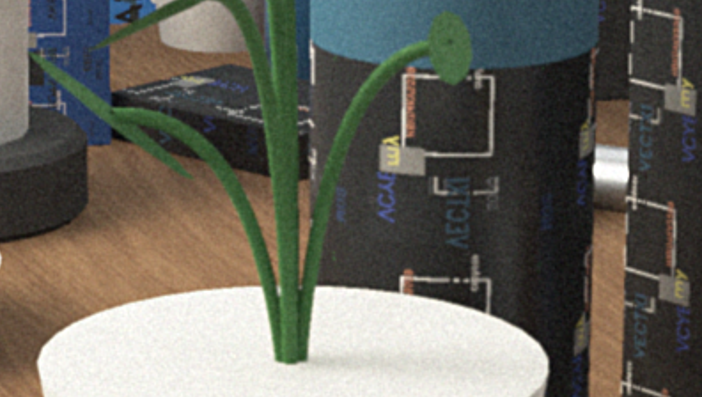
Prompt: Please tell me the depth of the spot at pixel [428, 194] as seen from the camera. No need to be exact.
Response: 41 inches.

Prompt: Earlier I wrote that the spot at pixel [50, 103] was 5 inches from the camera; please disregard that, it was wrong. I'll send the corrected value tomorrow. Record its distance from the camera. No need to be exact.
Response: 61 inches.

